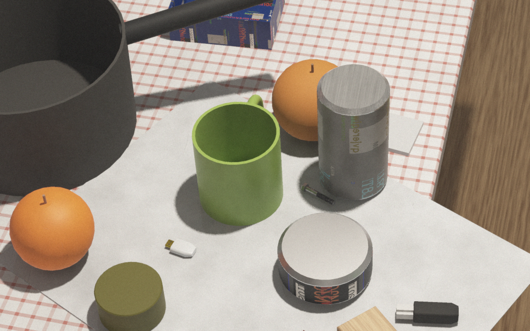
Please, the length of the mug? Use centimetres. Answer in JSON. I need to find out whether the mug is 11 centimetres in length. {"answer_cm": 11.6}
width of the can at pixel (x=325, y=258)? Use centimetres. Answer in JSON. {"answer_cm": 8.3}
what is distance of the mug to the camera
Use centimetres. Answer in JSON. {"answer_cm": 119.4}
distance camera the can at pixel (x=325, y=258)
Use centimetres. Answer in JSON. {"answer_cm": 116.2}
